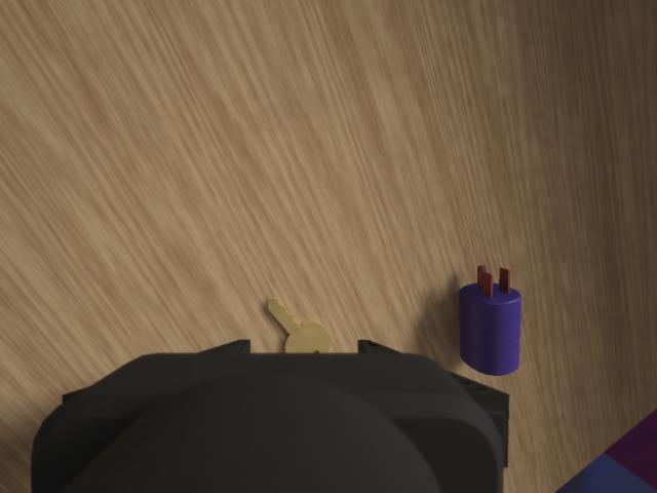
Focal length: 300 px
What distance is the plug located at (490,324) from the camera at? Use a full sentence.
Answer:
The distance between the lens and the plug located at (490,324) is 17.2 cm.
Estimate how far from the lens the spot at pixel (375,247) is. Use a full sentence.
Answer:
The distance from the camera to the spot at pixel (375,247) is 17.2 cm.
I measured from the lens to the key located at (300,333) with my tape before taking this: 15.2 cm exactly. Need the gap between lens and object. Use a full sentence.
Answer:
Measured from the camera, the key located at (300,333) is 15.2 cm away.
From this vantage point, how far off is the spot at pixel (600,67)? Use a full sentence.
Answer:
The z-distance from the camera to the spot at pixel (600,67) is 18.3 cm.
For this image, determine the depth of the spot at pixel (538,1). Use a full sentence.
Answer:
The spot at pixel (538,1) is at a depth of 16.1 cm.
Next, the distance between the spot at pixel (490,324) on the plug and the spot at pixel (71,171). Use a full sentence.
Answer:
Measured point to point, the spot at pixel (490,324) on the plug and the spot at pixel (71,171) are 20.2 cm apart.
